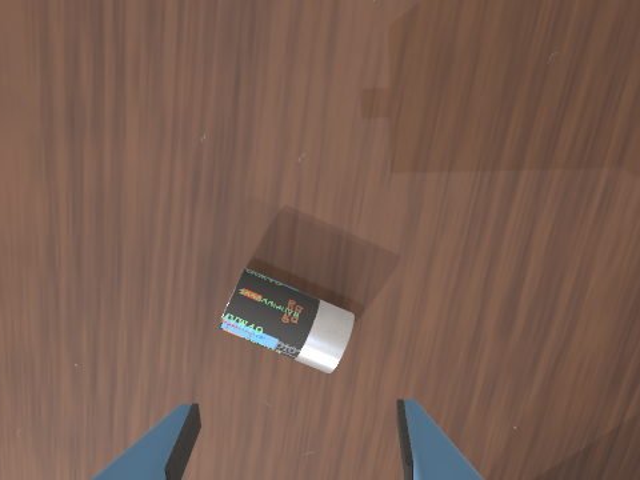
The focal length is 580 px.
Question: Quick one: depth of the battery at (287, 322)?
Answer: Approx. 282 mm.

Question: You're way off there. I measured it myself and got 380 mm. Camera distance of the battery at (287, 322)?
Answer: 380 mm.

